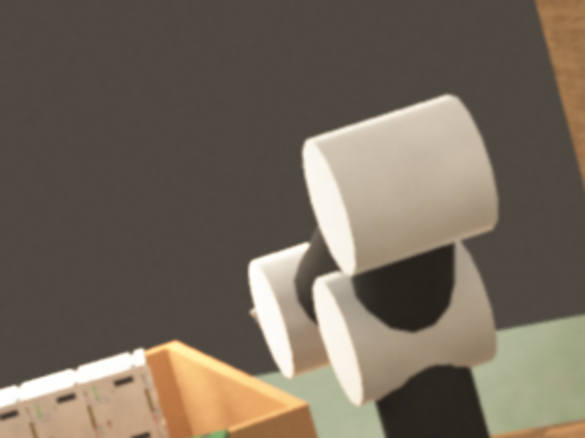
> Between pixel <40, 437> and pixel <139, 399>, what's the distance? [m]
0.09
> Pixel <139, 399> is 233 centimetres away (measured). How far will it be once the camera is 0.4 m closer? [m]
1.93
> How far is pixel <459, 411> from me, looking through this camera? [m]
2.2
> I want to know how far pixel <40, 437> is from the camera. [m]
2.33
